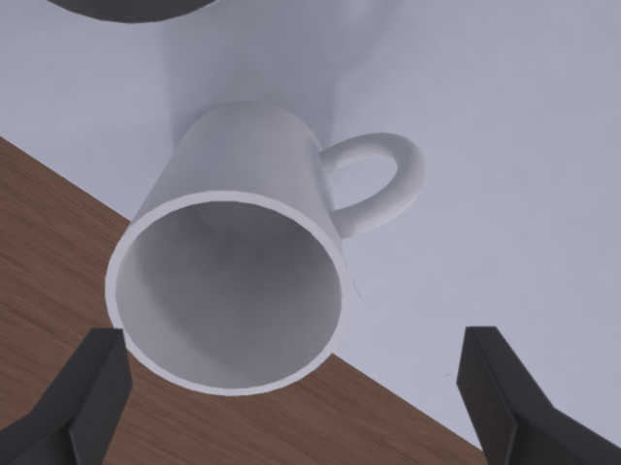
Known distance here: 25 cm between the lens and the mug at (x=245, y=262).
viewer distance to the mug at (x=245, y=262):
25 cm
